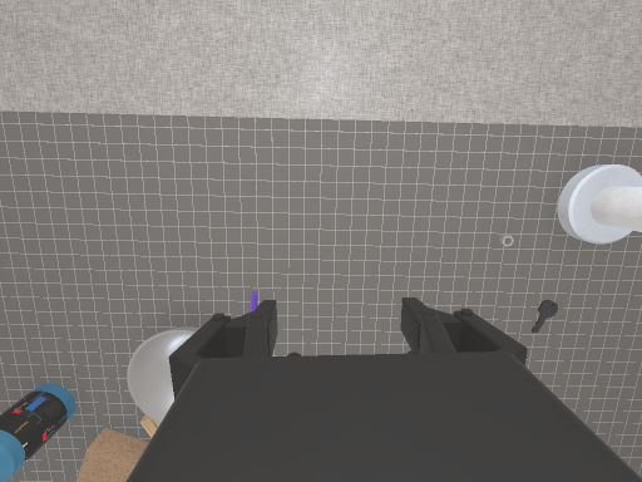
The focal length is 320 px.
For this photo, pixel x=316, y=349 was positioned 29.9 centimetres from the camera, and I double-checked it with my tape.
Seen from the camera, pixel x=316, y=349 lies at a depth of 29.9 centimetres.
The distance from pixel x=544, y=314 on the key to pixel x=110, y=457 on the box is 41.3 centimetres.
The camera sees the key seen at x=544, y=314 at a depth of 29 centimetres.
